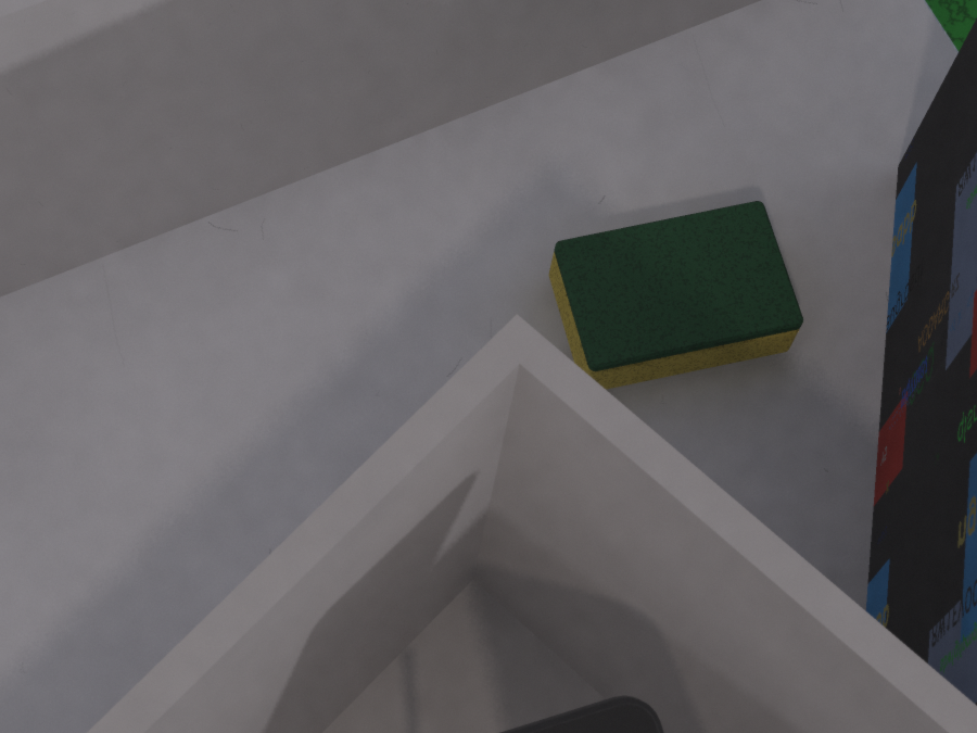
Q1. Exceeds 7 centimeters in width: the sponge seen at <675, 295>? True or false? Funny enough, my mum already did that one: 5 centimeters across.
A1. false

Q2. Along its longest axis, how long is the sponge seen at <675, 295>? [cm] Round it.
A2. approximately 7 centimeters

